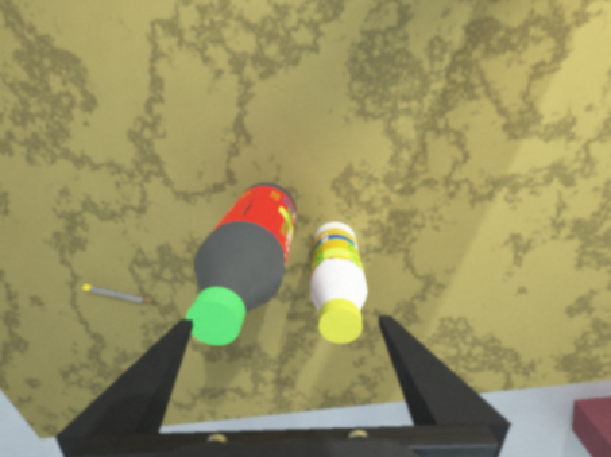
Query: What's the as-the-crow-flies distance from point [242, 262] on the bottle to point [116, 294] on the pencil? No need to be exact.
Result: 28 cm
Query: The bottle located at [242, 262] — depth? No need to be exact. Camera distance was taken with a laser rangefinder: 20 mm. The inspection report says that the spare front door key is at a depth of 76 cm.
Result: It looks closer to 20 cm, so I'd double-check that 20 mm.
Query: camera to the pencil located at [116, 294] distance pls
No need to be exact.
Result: 39 cm
